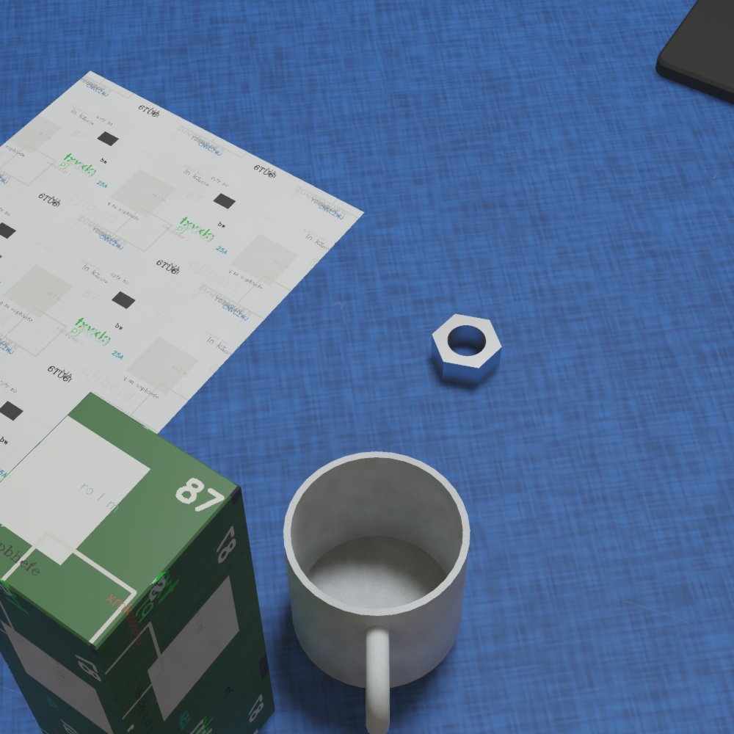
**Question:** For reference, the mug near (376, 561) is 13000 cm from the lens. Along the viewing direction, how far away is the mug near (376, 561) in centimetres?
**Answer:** It looks closer to 66.4 cm, so I'd double-check that 13000 cm.

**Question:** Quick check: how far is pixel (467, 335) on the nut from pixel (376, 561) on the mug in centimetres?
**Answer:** 14.1 cm

